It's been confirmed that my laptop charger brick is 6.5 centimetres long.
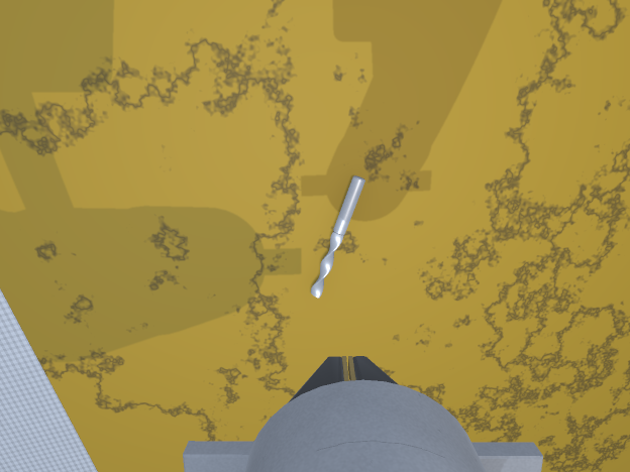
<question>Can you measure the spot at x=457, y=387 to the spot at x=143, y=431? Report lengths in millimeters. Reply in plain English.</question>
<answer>Measured in 3D, the distance from the spot at x=457, y=387 to the spot at x=143, y=431 is 323 mm.</answer>
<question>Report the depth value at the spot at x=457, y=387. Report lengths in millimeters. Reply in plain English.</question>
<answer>The camera is separated from the spot at x=457, y=387 by 424 mm.</answer>
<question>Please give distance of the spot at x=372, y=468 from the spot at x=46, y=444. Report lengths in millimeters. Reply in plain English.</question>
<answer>The spot at x=372, y=468 and the spot at x=46, y=444 are 1491 mm apart.</answer>
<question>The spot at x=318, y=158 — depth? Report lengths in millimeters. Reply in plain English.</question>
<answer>The distance between the lens and the spot at x=318, y=158 is 331 mm.</answer>
